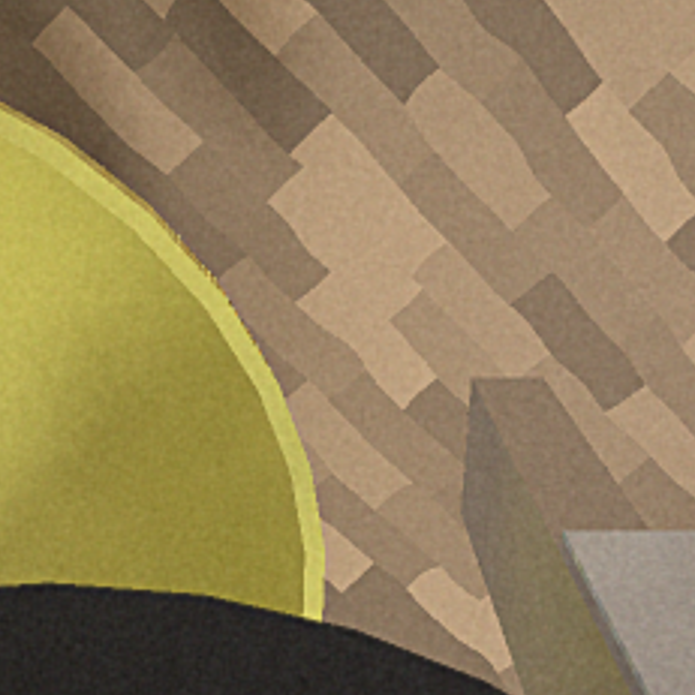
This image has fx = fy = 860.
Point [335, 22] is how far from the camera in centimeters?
It's 14.9 cm away.
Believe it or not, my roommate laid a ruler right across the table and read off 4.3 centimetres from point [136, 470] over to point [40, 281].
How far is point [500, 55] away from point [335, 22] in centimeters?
Straight line: 3.1 cm.
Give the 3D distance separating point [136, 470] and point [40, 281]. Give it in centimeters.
Straight line: 4.3 cm.
